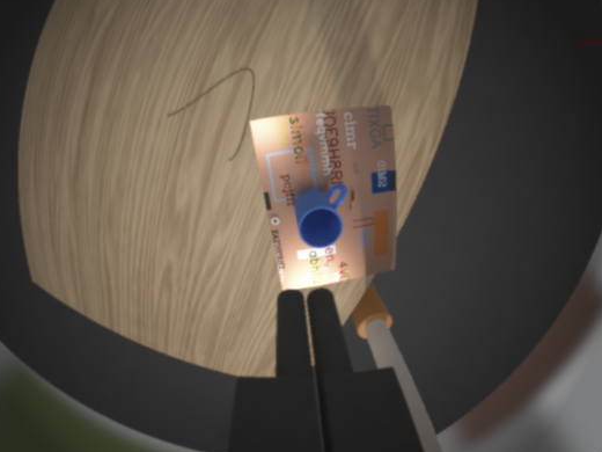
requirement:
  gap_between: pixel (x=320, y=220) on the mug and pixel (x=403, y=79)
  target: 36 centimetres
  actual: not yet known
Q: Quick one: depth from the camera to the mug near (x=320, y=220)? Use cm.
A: 44.7 centimetres.
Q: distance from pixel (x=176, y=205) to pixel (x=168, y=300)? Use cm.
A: It comes to 24.2 centimetres.
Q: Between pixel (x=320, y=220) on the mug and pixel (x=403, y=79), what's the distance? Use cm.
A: Somewhere around 30.7 centimetres.
